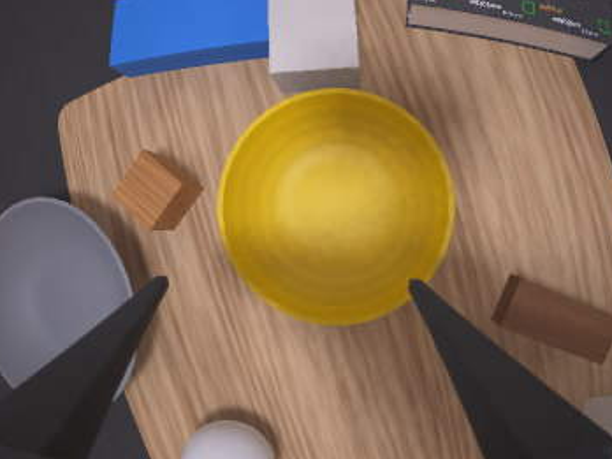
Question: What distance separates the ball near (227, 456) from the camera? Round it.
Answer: 21 centimeters

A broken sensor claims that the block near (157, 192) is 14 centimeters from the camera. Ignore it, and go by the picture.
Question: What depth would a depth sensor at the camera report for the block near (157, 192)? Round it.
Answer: 23 centimeters

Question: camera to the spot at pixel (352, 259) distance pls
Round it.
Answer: 25 centimeters

